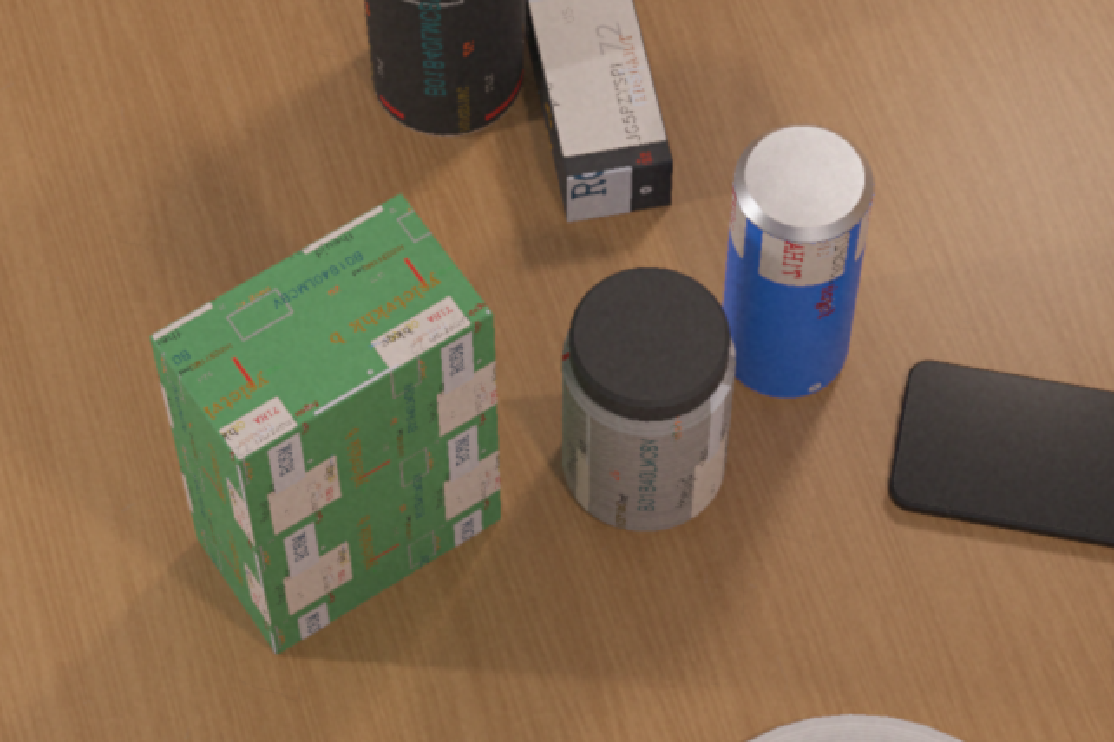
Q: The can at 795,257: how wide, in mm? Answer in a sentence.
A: The true width of the can at 795,257 is 51 mm.
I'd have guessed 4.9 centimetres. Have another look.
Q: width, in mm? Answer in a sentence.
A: The true width of the can at 795,257 is 51 mm.
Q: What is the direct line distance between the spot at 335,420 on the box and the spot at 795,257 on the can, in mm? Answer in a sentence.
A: A straight line from the spot at 335,420 on the box to the spot at 795,257 on the can would be 195 mm long.
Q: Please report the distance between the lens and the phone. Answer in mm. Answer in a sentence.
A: The z-distance from the camera to the phone is 1283 mm.
